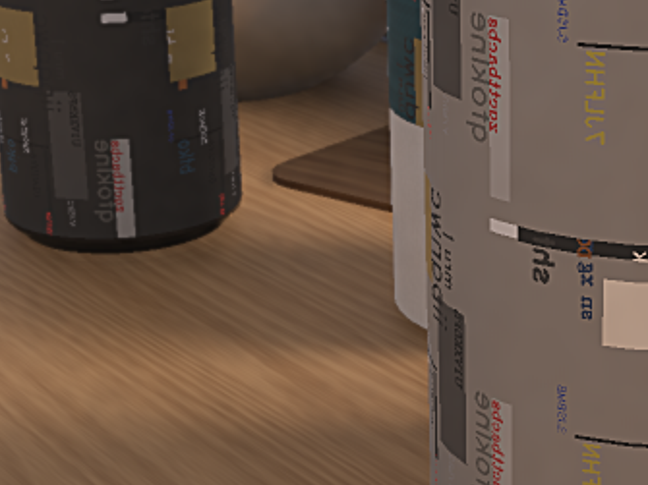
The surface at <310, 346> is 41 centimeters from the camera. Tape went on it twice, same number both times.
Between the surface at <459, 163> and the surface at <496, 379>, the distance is 3 centimeters.
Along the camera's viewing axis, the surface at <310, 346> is 41 centimeters out.
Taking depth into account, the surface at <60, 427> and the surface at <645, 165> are 16 centimeters apart.
